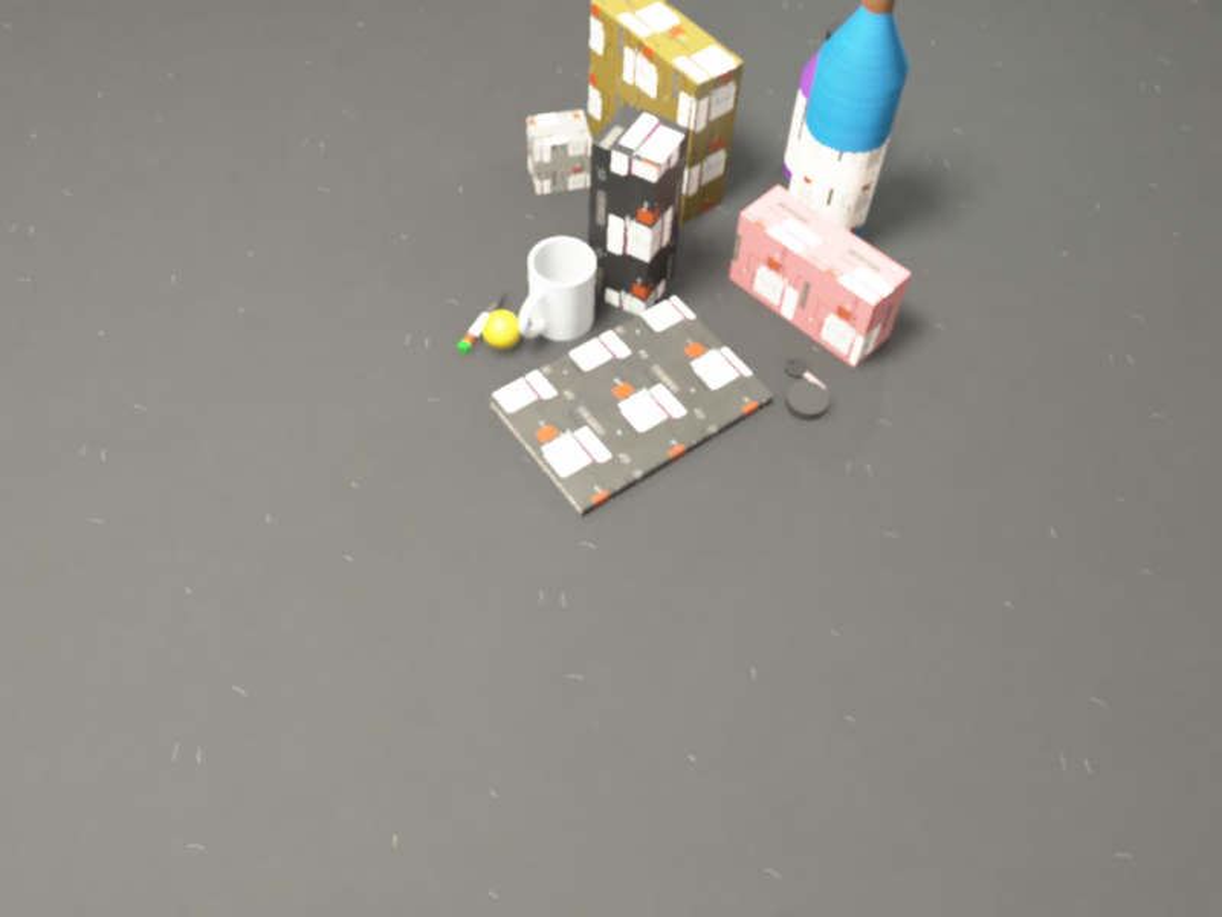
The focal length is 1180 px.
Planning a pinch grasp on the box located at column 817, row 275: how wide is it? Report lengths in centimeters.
11.1
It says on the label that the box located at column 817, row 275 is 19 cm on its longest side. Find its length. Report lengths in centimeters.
19
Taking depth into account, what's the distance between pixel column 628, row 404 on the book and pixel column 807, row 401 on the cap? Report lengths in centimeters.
18.2
